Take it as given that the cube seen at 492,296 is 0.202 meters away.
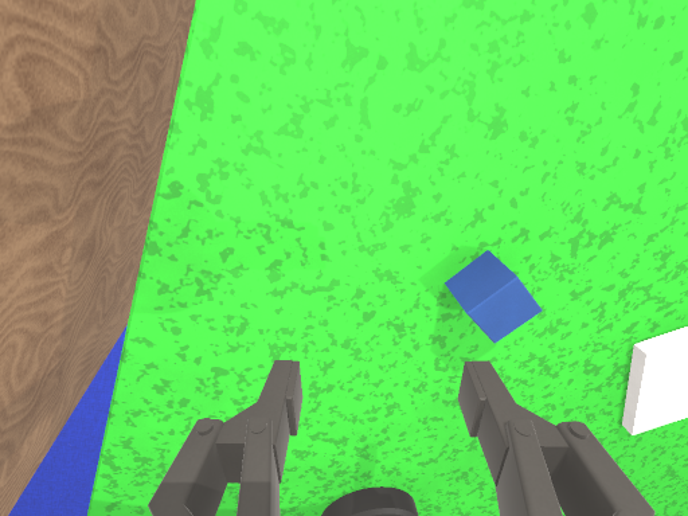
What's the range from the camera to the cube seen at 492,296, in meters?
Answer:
0.202 meters.
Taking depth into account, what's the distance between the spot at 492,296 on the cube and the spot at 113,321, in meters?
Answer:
0.641 meters.
